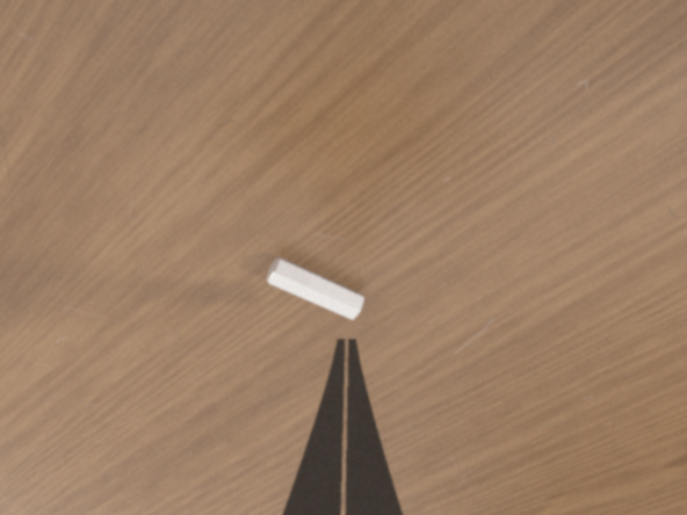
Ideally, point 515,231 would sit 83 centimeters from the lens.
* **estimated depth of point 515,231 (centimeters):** 15.6
